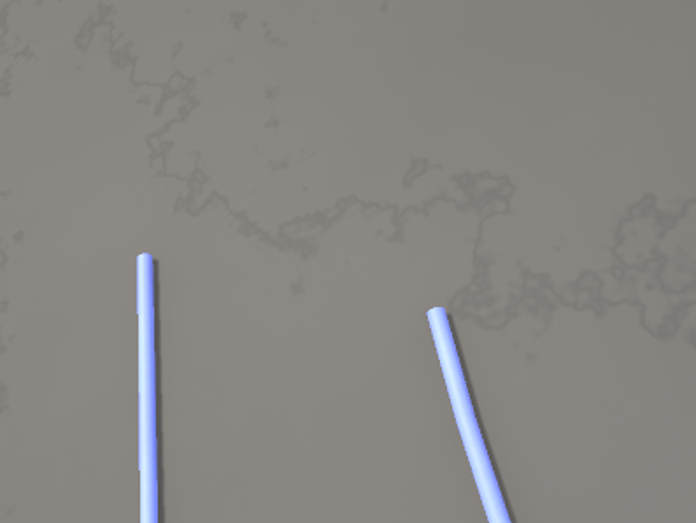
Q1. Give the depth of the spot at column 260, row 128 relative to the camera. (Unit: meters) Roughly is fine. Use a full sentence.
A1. The camera is separated from the spot at column 260, row 128 by 0.28 m.

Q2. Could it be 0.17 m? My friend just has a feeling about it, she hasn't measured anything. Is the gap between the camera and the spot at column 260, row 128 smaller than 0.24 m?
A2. no

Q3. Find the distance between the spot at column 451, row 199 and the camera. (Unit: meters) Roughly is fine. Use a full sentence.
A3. The distance from the camera to the spot at column 451, row 199 is 0.24 m.

